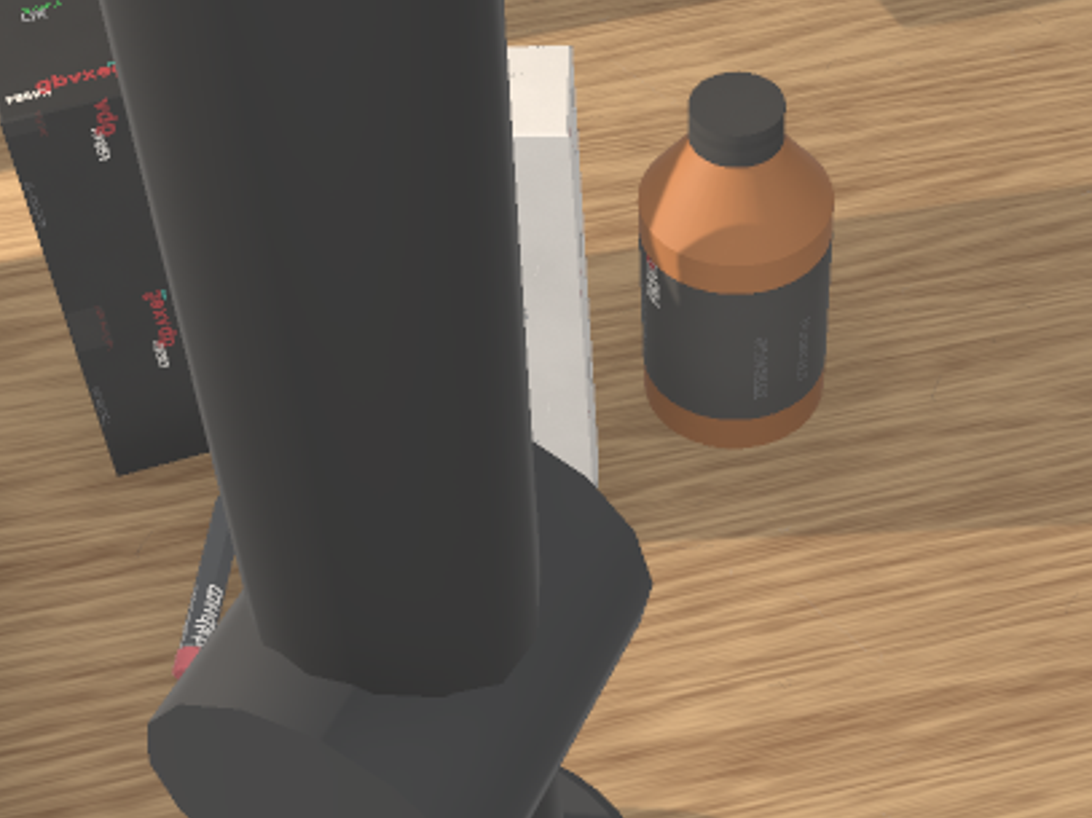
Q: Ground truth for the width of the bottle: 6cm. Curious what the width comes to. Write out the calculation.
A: Actual span = 6.0 cm (given)
So the width is 6.0 cm.
